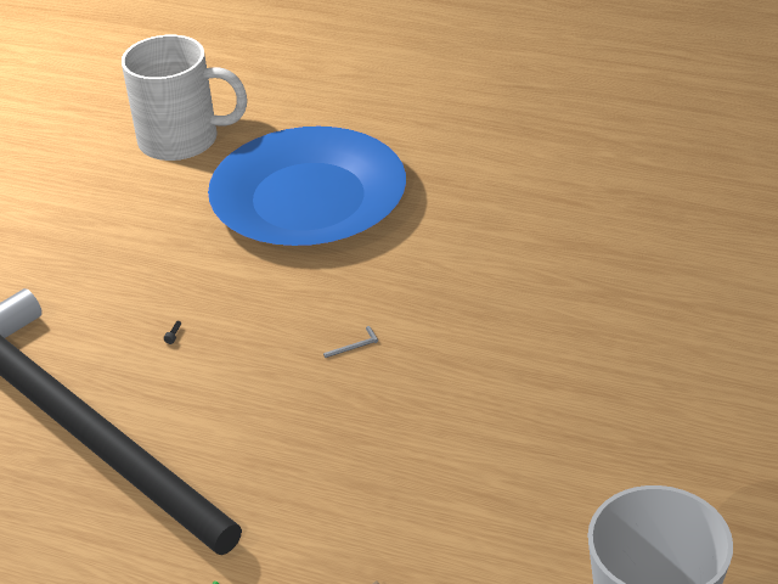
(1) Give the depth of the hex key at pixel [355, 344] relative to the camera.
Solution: 1168mm
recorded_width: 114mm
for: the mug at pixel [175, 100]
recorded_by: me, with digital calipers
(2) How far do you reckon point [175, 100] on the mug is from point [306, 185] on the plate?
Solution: 159mm
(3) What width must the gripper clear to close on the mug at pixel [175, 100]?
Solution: 114mm
